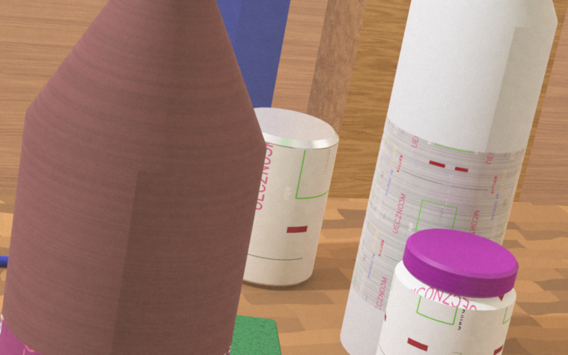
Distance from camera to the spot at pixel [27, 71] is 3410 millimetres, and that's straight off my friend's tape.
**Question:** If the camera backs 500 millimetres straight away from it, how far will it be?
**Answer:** Going by the figure you gave, it's 3910 millimetres.

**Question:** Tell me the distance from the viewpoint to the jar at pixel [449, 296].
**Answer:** The depth is 756 millimetres.

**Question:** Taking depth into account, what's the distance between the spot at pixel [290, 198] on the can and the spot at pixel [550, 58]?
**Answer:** Straight line: 1683 millimetres.

